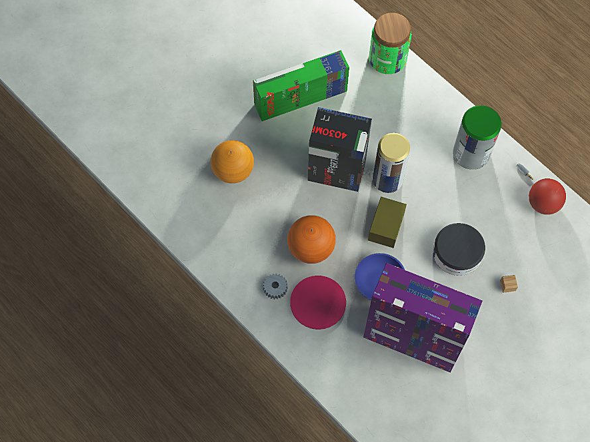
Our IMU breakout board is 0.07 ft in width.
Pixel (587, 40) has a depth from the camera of 9.6 ft.
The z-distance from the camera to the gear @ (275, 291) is 6.2 ft.
